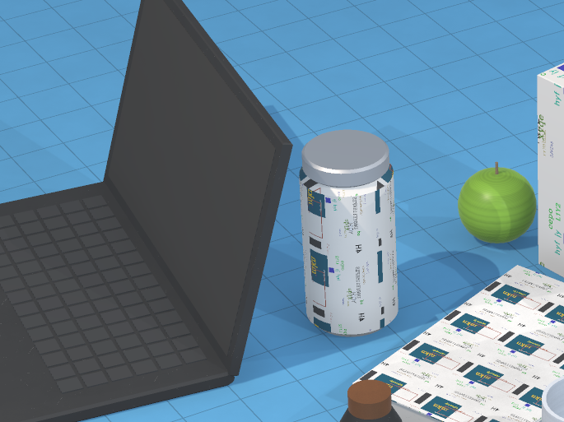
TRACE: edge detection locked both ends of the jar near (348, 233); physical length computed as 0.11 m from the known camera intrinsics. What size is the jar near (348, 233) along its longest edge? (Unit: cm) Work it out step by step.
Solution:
True size: about 11.0 cm (from the question)
There's nothing to calculate: the length is 11.0 cm.
